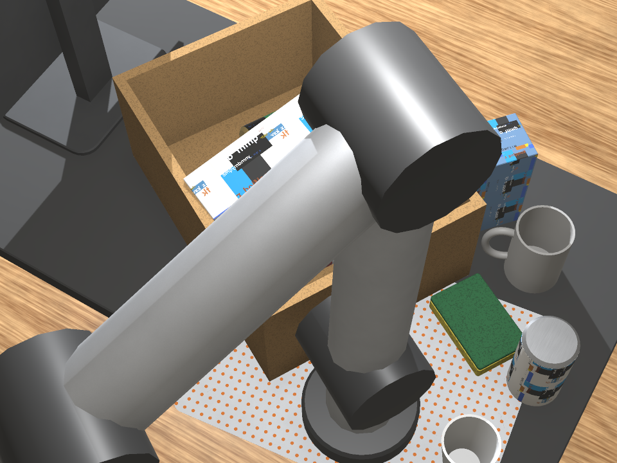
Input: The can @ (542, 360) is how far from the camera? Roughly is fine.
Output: Roughly 45 inches
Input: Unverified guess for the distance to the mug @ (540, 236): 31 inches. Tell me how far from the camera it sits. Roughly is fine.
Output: Roughly 53 inches
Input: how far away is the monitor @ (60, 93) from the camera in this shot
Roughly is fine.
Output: Roughly 59 inches
